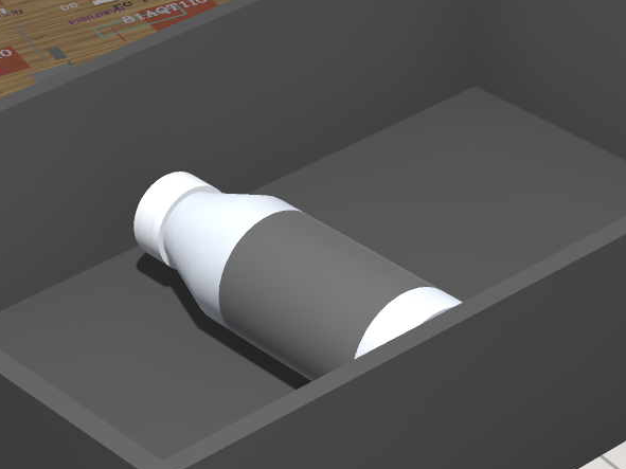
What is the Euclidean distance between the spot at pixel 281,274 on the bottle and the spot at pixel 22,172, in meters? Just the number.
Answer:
0.102
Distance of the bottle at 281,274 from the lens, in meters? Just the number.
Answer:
0.91
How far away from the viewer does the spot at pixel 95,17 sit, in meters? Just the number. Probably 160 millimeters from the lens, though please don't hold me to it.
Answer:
2.734
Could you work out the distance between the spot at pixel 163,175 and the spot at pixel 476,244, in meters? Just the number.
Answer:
0.109
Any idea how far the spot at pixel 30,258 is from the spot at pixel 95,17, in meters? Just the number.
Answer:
1.777
